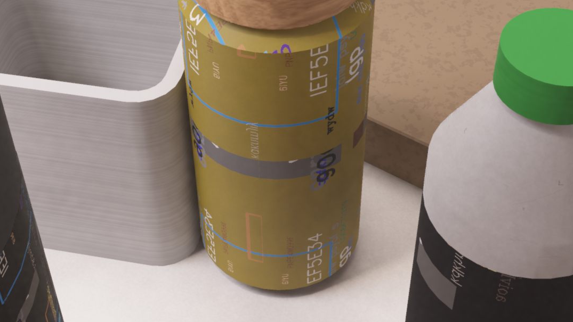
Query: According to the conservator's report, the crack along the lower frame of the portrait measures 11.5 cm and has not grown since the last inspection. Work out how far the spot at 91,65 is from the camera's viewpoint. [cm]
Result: About 44.8 centimeters
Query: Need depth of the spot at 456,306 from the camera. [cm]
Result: About 30.4 centimeters
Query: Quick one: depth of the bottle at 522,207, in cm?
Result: About 27 centimeters
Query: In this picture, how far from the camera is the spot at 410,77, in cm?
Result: About 42.6 centimeters
